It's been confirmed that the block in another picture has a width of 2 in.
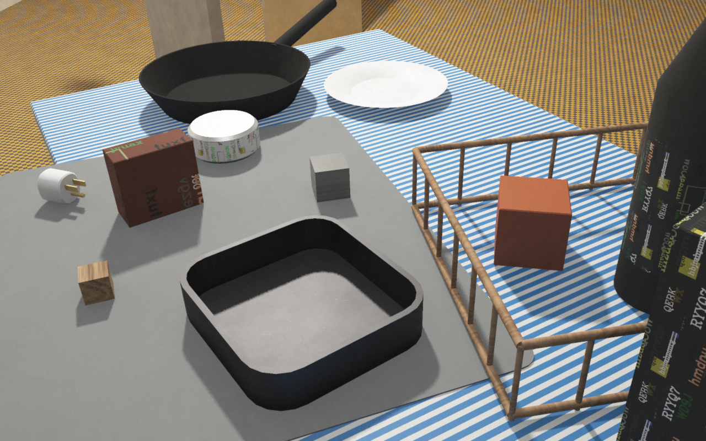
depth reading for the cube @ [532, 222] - 23.7 in
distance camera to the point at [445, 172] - 31 in
